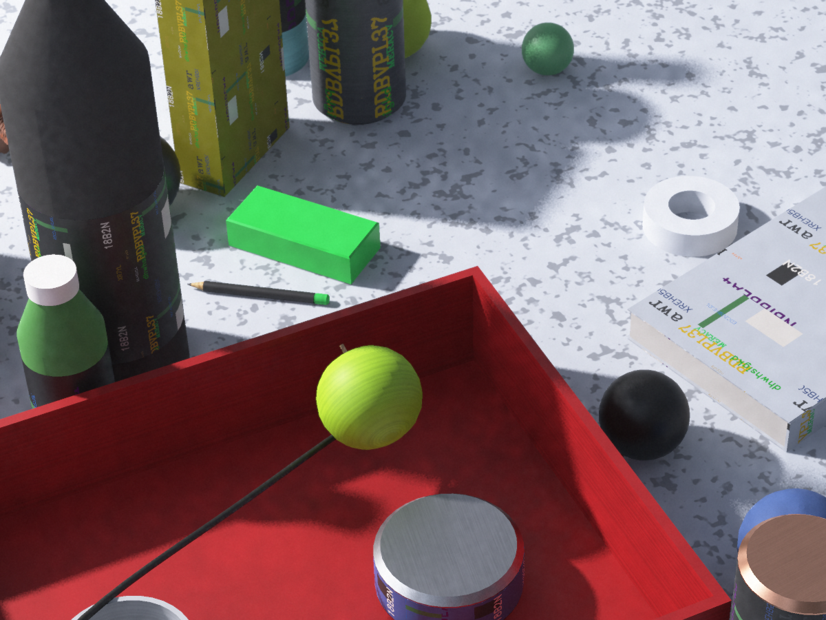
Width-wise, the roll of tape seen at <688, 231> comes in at 64mm.
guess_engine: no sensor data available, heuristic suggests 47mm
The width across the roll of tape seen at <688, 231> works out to 64mm.
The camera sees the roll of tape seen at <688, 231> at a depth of 1364mm.
